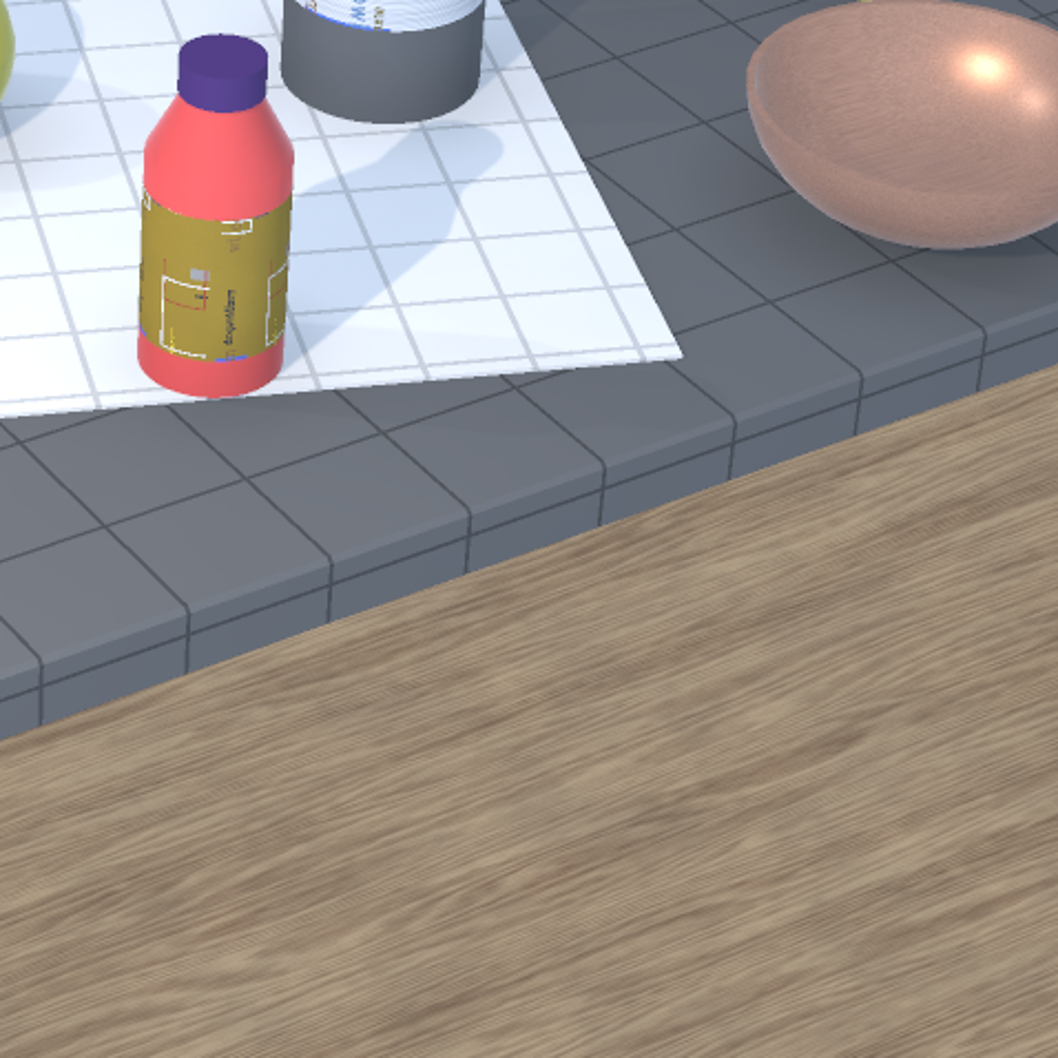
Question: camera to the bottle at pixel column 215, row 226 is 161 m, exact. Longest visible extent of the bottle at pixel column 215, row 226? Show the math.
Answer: 161 m can't be right, so I'll go by the picture.
Depth ~ 161.2 cm
Opposite edges: (207, 397), (224, 35)
Span in pixels = sqrt((224 - 207)**2 + (397 - 35)**2) = 362 px
Focal length ~ 4770 px
Real span = depth * span in pixels / focal length = 161.2 * 362 / 4770 = 12.2 cm
